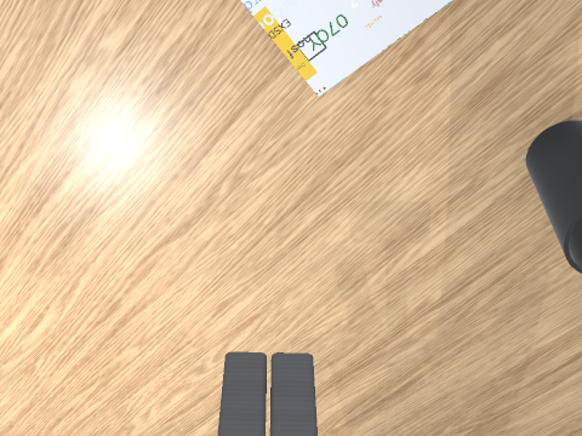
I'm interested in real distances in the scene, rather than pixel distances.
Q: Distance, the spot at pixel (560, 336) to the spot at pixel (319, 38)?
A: 38.5cm
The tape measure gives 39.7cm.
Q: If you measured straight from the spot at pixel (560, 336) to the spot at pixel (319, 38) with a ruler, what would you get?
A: 39.7cm
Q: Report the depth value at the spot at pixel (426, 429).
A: 66.6cm
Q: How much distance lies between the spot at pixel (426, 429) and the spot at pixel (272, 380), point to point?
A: 60.3cm
